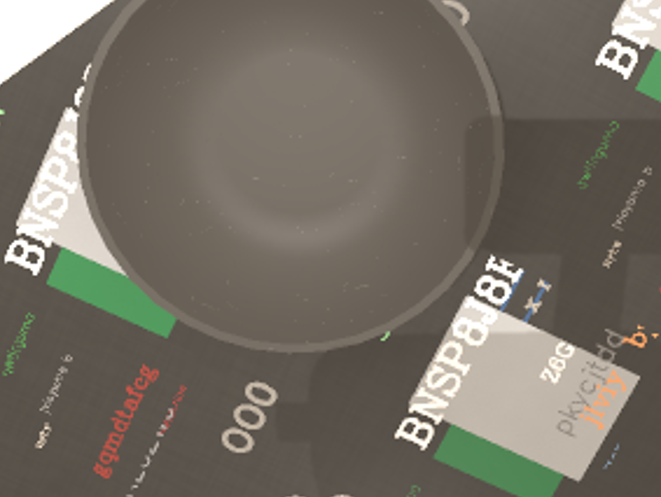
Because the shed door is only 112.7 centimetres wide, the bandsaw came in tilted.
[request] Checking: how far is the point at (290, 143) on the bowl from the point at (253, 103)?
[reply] Roughly 1.8 centimetres.
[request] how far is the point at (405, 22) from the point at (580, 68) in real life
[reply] Roughly 6.4 centimetres.
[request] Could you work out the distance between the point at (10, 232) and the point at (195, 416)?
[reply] Roughly 9.3 centimetres.
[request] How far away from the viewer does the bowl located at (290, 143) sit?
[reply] Roughly 37.9 centimetres.
